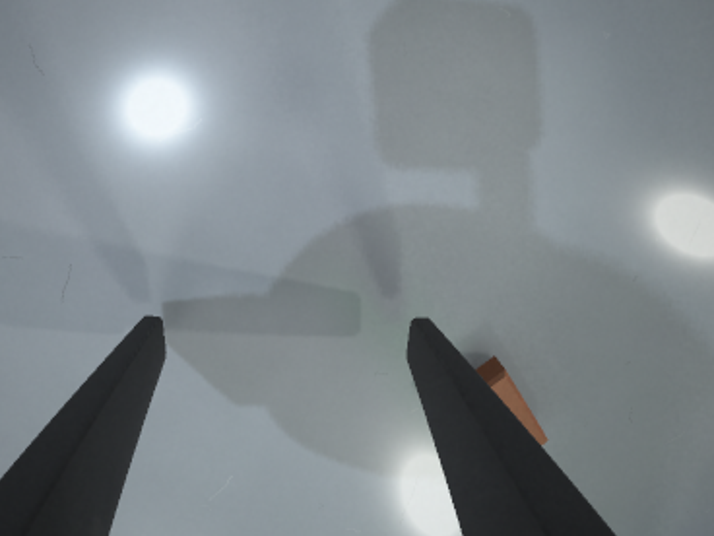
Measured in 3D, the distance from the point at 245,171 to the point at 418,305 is 2.6in.
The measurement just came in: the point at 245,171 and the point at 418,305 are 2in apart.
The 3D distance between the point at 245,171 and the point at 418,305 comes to 2in.
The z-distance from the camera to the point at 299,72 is 3.6in.
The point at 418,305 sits 4.5in from the camera.
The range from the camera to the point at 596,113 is 4.1in.
